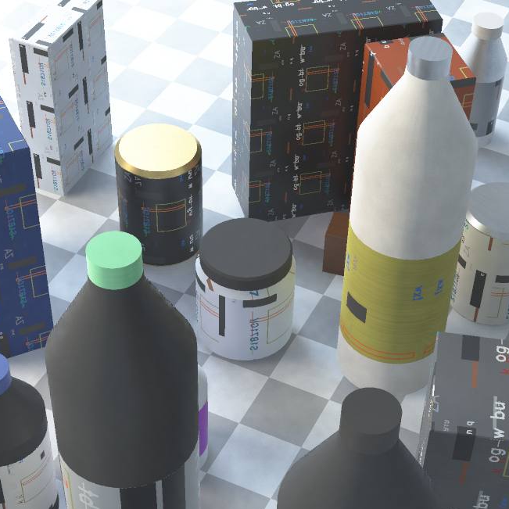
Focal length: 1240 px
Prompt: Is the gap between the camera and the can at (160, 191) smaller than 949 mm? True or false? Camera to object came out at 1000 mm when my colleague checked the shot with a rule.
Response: false

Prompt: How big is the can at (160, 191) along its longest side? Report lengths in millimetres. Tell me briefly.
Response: The overall length of the can at (160, 191) works out to 121 mm.

